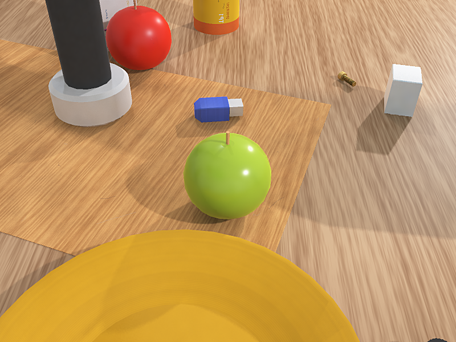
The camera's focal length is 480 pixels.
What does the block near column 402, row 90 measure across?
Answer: 3.2 centimetres.
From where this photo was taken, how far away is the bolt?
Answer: 53.4 centimetres.
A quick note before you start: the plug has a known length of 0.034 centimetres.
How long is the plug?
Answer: It looks closer to 4.8 centimetres, so I'd double-check that 0.034 centimetres.
